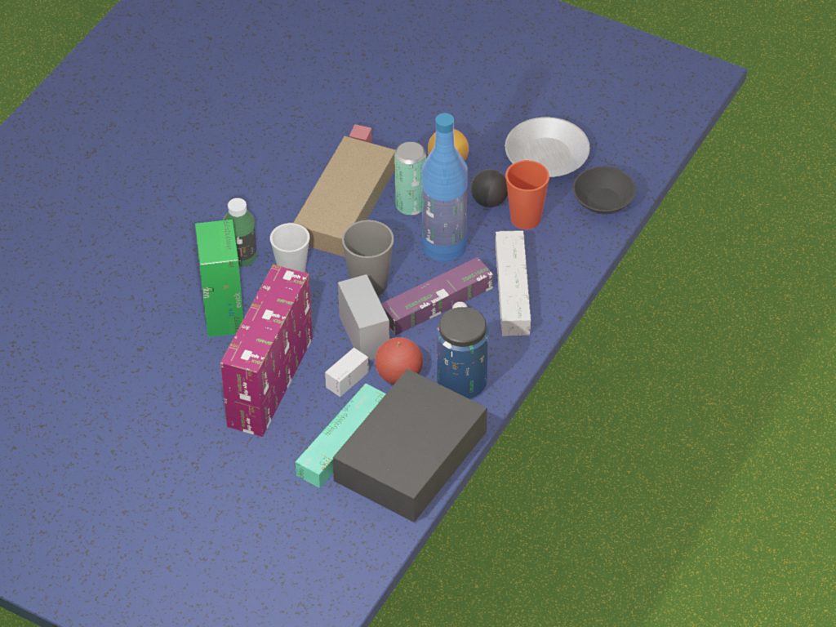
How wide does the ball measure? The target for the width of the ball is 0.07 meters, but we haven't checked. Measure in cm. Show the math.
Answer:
Depth: about 433.2 cm
Edge pixels: (471, 188), (506, 188)
Span in pixels = 506 - 471 = 35 px
Focal length: about 2510 px
Physical span = depth * span in pixels / focal length = 433.2 * 35 / 2510 = 6.0 cm
